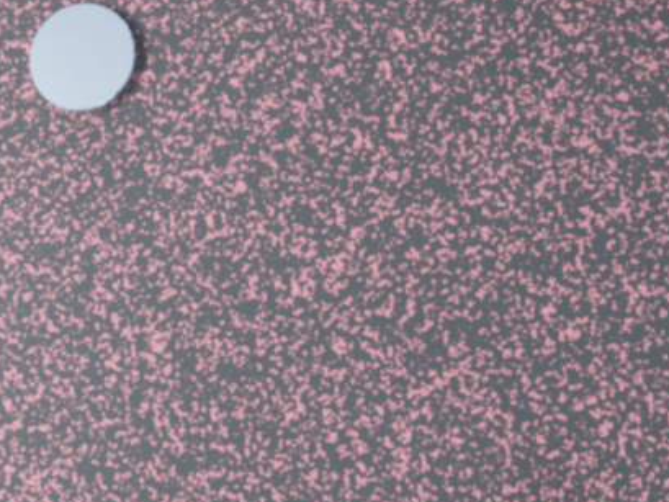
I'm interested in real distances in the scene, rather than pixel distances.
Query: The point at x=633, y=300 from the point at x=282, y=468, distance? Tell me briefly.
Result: approx 7.5 cm
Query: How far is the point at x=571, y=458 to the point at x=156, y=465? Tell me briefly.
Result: About 8.1 cm apart.
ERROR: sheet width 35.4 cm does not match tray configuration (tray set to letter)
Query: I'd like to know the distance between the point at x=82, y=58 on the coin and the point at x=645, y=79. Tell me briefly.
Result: About 11.4 cm, straight-line.
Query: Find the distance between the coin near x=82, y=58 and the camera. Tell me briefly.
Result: 23.7 cm from the camera.
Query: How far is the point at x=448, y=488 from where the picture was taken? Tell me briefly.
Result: Maybe 21.7 cm.
